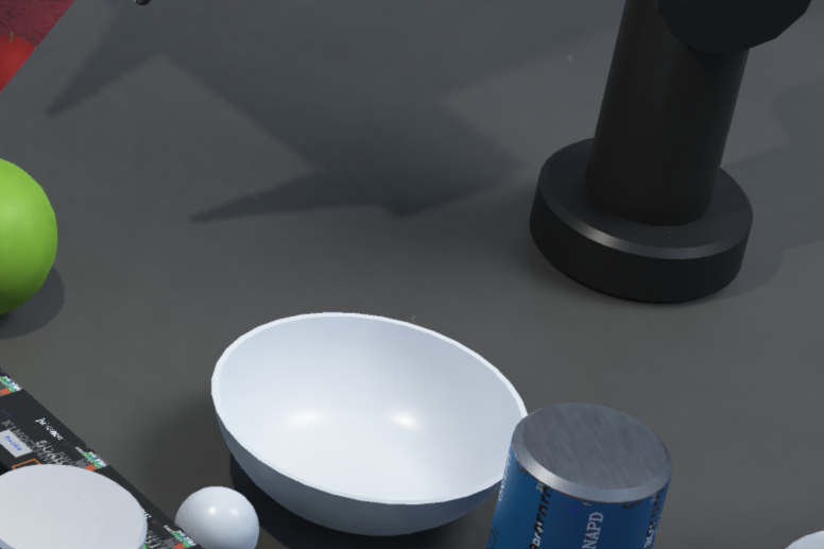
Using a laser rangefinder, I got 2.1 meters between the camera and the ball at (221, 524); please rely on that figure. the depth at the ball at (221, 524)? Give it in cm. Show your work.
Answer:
Depth: about 210.0 cm, as given
Answer: 210.0 cm
